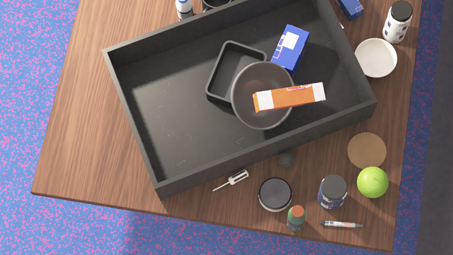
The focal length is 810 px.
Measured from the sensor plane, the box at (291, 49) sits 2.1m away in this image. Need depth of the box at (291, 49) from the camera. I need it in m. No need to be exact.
2.1m
